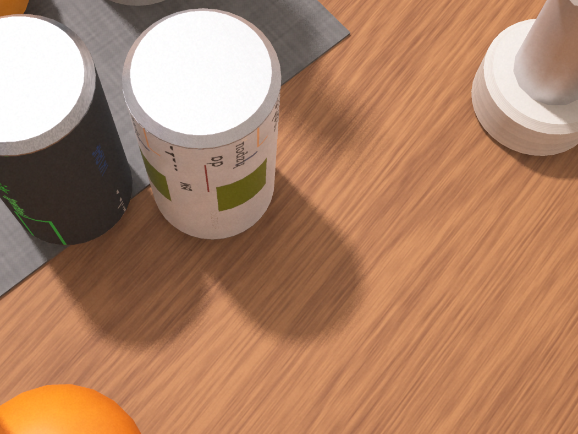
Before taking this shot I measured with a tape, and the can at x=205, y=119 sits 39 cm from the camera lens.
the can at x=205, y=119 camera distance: 39 cm.
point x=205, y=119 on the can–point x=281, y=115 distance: 17 cm.
